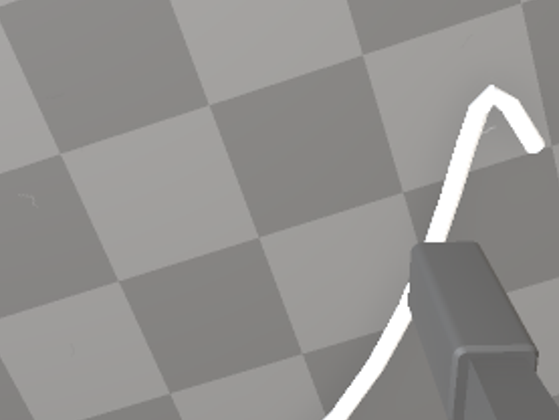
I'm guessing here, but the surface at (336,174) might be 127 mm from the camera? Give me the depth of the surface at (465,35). 211 mm
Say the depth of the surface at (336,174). 227 mm
